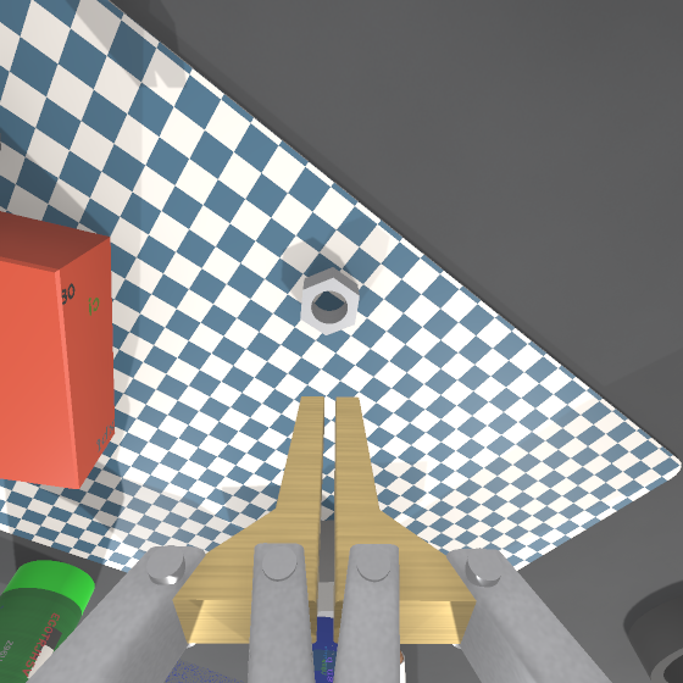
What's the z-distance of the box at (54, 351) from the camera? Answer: 12.1 centimetres
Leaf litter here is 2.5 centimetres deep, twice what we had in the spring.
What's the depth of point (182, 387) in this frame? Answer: 16.8 centimetres
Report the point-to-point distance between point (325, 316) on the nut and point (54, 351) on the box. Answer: 8.5 centimetres
